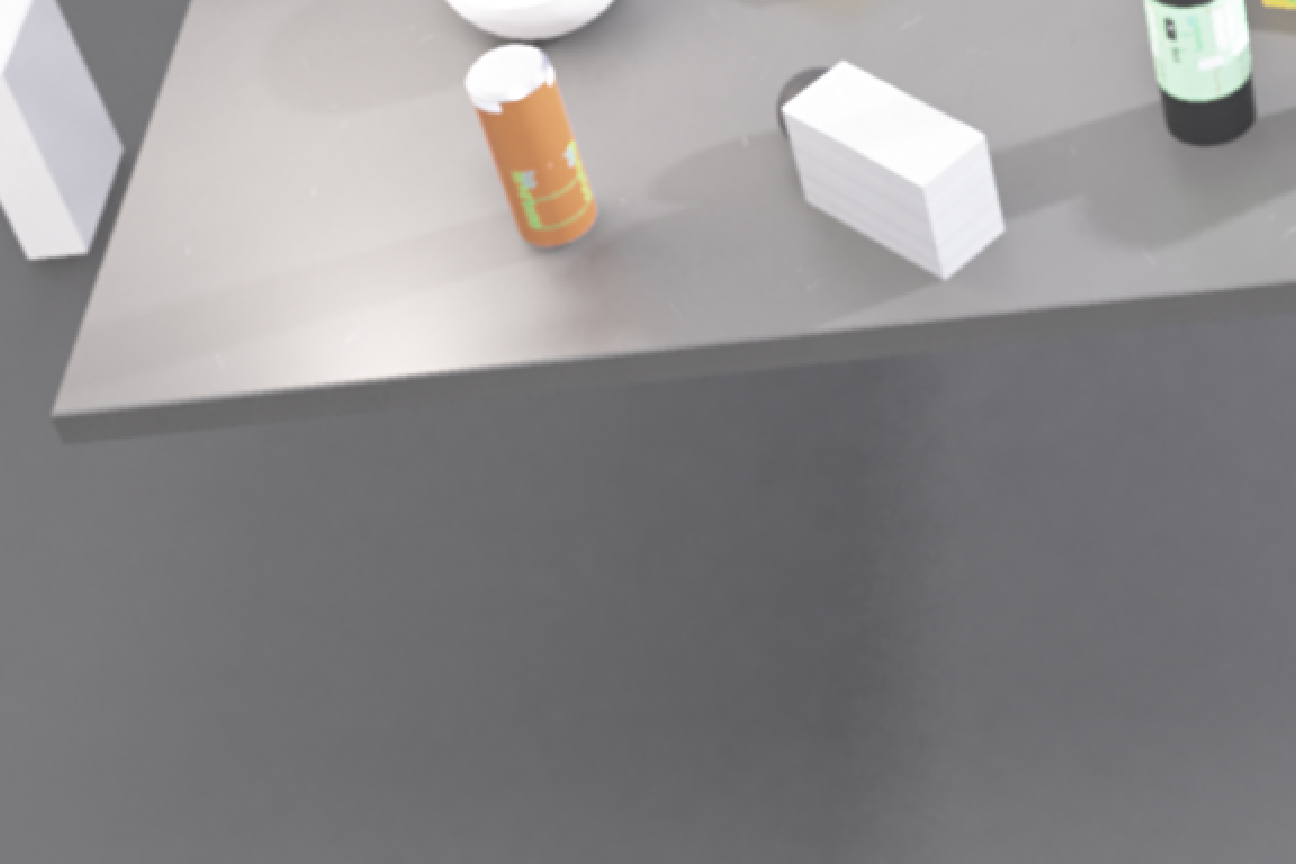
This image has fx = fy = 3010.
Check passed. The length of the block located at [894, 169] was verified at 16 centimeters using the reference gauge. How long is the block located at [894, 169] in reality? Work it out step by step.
Real span = 16.0 cm (from the question)
No estimate is needed, so the answer is 16.0 cm.
